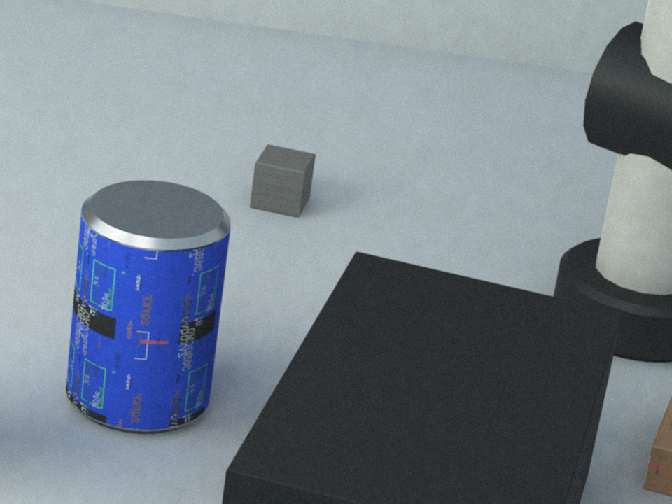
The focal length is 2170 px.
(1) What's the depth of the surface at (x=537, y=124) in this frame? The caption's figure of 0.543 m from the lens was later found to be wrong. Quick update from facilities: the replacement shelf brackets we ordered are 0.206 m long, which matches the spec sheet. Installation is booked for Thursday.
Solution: approx. 1.527 m
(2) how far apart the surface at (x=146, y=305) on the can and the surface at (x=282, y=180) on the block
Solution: approx. 0.294 m
